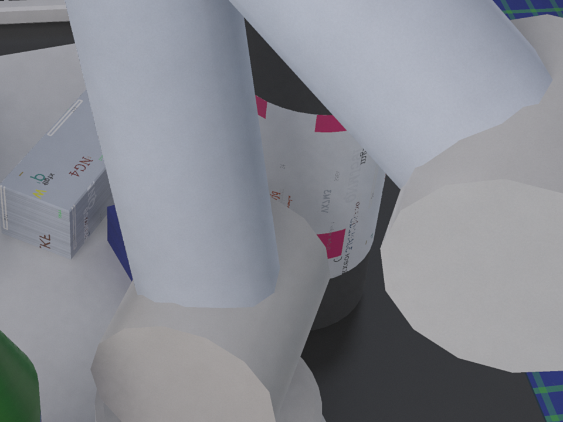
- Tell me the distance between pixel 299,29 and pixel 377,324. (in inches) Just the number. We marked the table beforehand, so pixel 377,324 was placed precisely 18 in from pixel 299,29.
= 18
